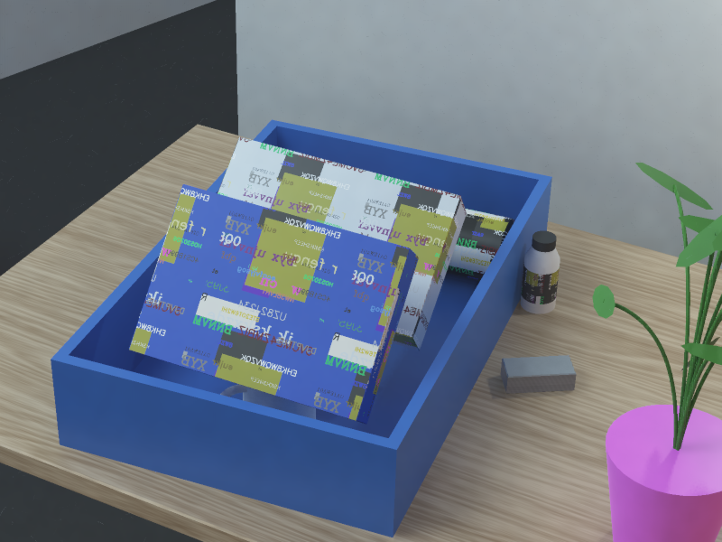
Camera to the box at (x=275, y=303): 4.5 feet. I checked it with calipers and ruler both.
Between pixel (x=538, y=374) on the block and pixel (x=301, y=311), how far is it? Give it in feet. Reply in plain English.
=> It comes to 0.9 feet.
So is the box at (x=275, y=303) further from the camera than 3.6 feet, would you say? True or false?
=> True
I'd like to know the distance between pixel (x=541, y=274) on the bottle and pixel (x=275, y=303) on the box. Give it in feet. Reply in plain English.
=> It comes to 1.1 feet.
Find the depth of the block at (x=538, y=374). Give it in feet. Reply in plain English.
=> The camera is 4.9 feet from the block at (x=538, y=374).
